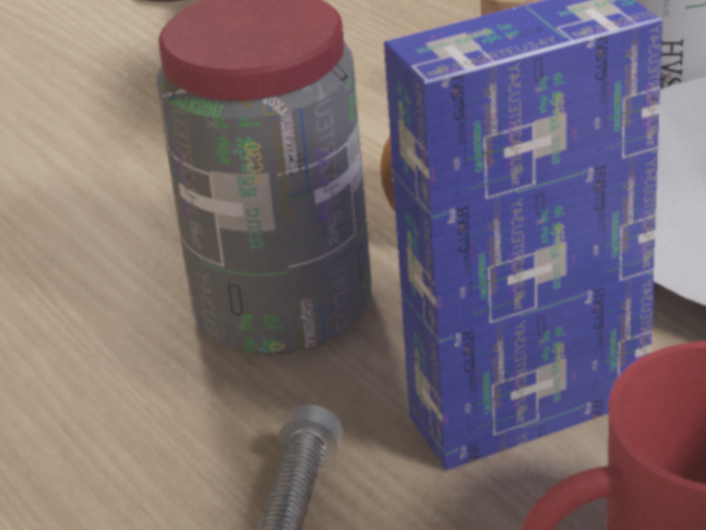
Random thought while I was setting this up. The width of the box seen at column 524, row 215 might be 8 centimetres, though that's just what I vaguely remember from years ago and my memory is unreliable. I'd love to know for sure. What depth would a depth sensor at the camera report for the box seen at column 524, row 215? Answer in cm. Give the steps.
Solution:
Real span ≈ 10.1 cm
Endpoints: (398, 236), (655, 218)
Apparent span = √((655 - 398)² + (236 - 218)²) = 258 px
Focal length ≈ 1460 px
Distance from the camera = focal length · real span / apparent span = 1460 · 10.1 / 258 = 57.2 cm
